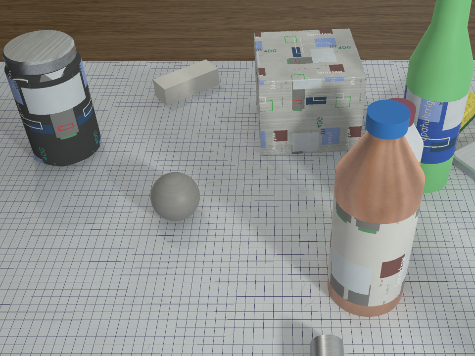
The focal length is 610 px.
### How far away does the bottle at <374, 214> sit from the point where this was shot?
0.441 m

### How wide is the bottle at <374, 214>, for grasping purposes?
0.064 m

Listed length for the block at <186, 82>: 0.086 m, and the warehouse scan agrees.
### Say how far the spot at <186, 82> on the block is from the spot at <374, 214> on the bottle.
0.402 m

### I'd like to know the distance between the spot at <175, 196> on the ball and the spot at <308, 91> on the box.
0.179 m

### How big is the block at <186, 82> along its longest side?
0.086 m

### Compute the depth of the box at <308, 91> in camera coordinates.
0.637 m

